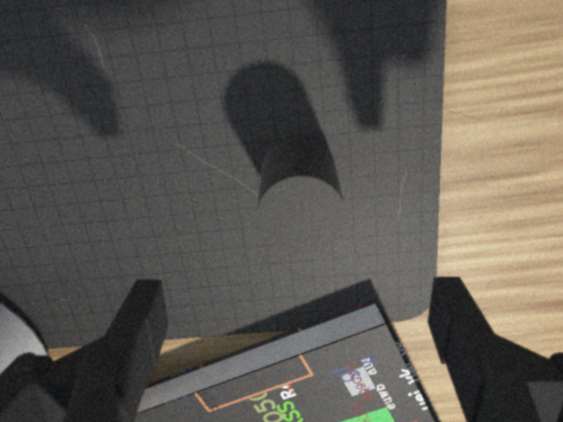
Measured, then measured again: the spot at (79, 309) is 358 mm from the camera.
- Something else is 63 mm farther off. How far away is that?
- That comes to 421 mm.
